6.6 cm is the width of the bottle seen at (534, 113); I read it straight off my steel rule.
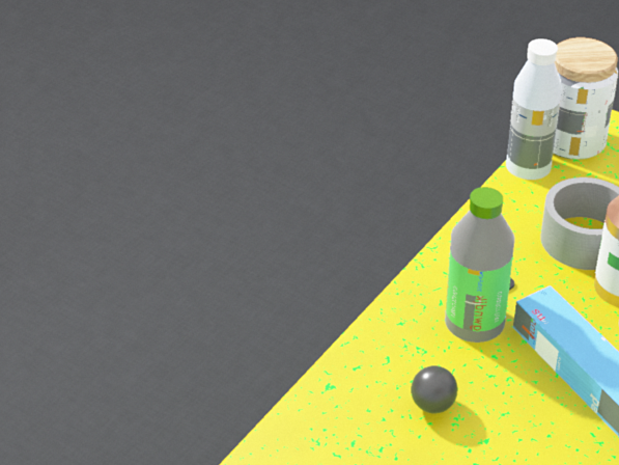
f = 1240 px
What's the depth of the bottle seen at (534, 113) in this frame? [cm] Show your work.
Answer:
Physical span ≈ 6.6 cm (as stated)
Opposite edges: (512, 106), (558, 112)
Apparent span = √((558 − 512)² + (112 − 106)²) = 46 px
Distance = focal length × physical span ÷ apparent span = 1240 × 6.6 ÷ 46 = 177.9 cm
